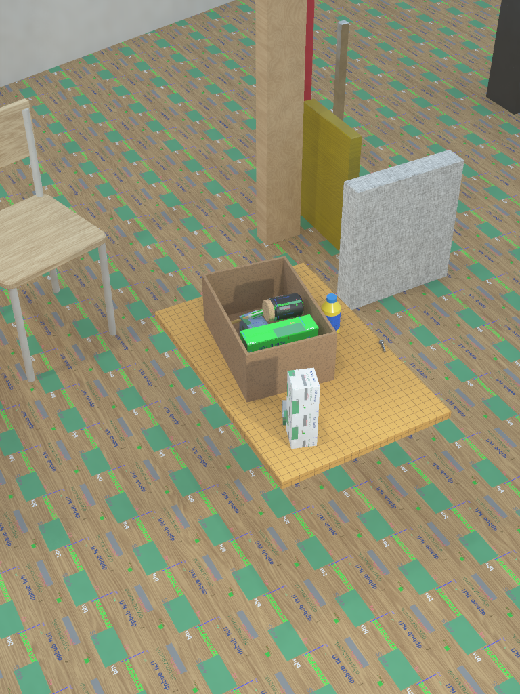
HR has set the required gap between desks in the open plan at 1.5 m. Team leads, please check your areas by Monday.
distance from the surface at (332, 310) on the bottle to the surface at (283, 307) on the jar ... 0.17 m.
